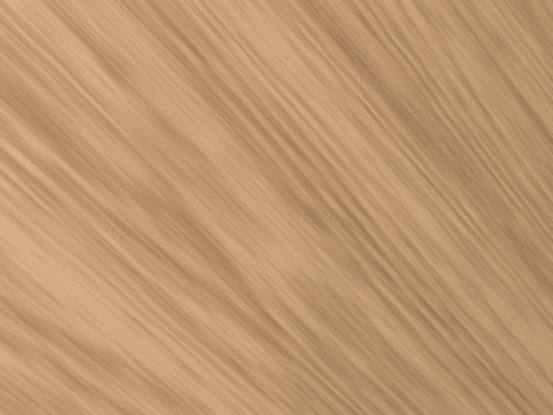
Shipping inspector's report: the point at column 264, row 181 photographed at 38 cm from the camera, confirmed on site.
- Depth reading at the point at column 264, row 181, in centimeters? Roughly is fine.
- 38 cm.
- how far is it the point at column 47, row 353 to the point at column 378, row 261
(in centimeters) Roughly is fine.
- Roughly 22 cm.
